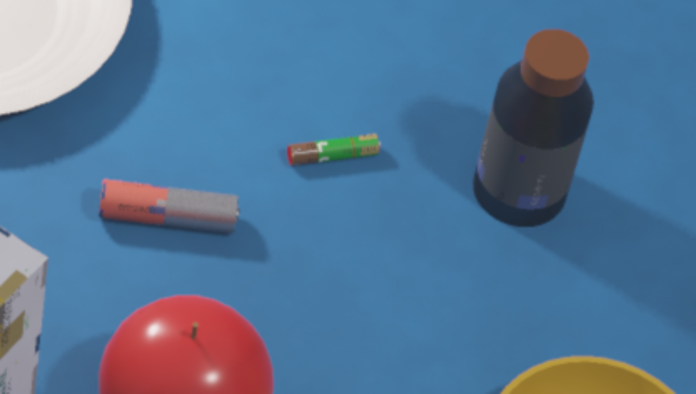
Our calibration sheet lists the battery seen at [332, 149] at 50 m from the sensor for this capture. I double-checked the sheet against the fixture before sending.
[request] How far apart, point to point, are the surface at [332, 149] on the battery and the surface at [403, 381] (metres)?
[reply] approx. 0.13 m
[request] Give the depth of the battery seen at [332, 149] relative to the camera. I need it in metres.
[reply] That 50 m doesn't fit this picture. I'd estimate 1.72 m.
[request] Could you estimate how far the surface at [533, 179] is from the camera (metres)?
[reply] approx. 1.69 m
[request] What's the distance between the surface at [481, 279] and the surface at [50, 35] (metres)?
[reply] approx. 0.25 m
